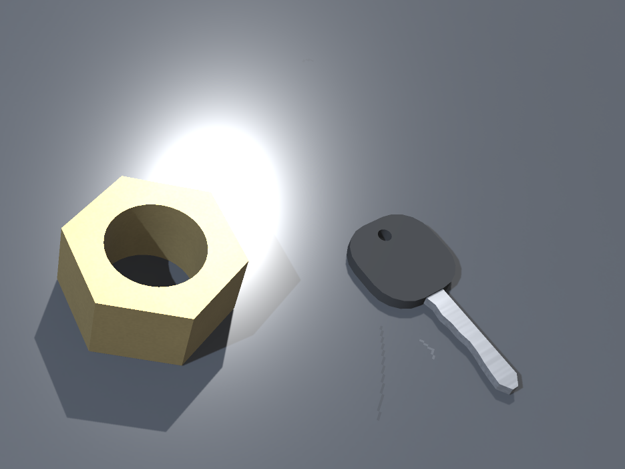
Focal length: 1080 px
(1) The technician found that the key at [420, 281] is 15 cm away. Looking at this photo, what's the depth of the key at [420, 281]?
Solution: That's 15 cm.
